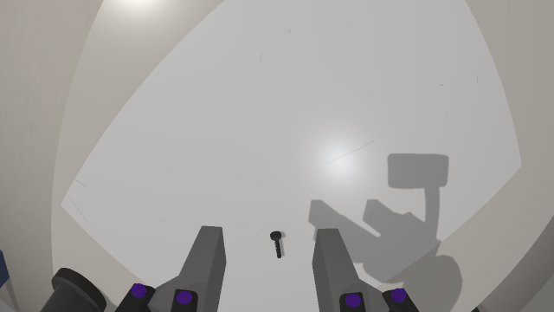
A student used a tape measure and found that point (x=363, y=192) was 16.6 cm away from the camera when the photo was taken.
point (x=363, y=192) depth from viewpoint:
16.6 cm.
